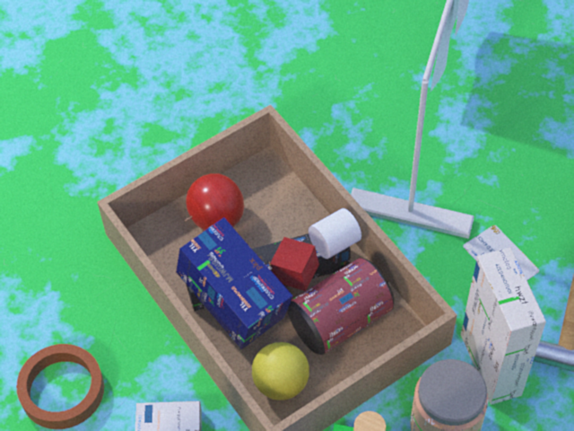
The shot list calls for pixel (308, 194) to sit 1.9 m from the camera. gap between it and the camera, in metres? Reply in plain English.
Approximately 1.59 m.
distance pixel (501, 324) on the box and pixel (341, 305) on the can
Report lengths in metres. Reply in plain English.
The distance is about 0.2 m.
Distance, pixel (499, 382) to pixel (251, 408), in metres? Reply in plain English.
Close to 0.28 m.
